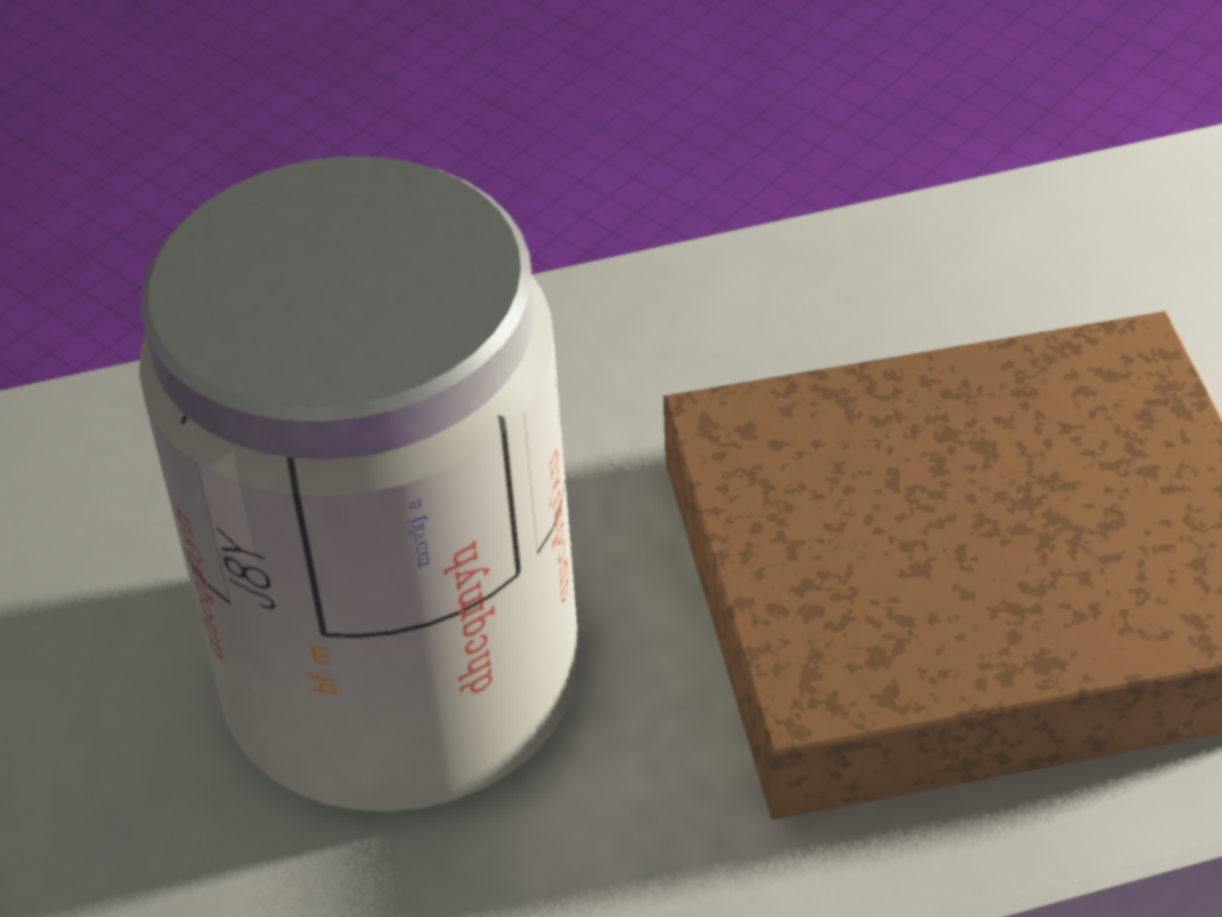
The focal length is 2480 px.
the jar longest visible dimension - 15 centimetres
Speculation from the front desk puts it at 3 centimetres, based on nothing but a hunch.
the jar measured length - 15 centimetres
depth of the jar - 51 centimetres
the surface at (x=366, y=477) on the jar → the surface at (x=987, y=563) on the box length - 17 centimetres
